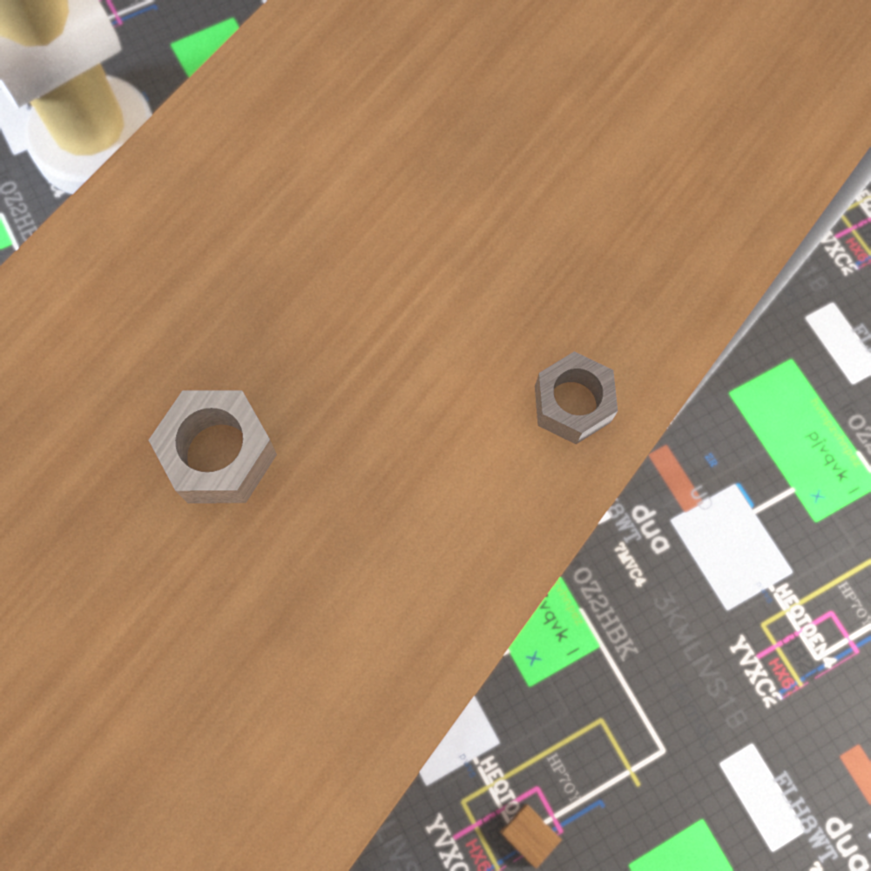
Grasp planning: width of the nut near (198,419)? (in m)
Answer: I'd estimate 0.025 m.
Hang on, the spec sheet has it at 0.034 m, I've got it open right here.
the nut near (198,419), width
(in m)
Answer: 0.034 m
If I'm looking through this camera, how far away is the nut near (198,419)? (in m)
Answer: It's 0.33 m away.
